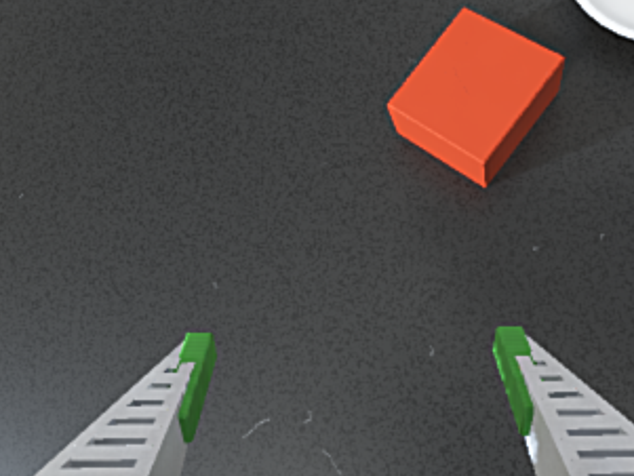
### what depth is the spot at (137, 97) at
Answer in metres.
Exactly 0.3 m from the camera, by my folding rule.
0.3 m

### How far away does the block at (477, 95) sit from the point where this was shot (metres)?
0.21 m

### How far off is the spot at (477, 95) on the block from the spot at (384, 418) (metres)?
0.13 m

